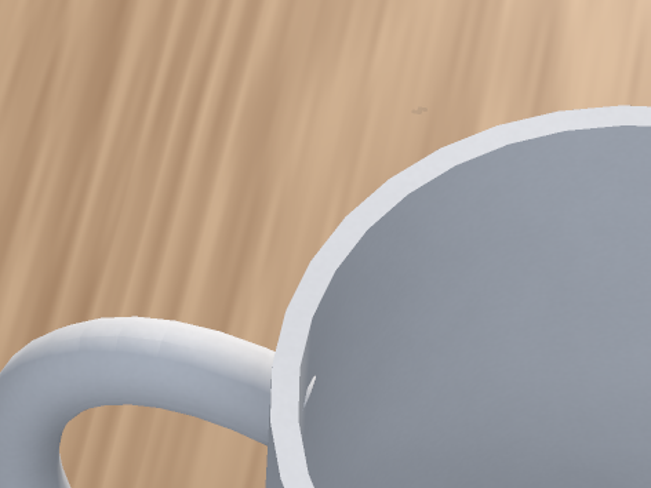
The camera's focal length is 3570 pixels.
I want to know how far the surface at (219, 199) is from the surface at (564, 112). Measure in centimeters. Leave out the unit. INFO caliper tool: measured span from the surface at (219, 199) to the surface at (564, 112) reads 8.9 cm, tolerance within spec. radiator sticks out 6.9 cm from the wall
8.9
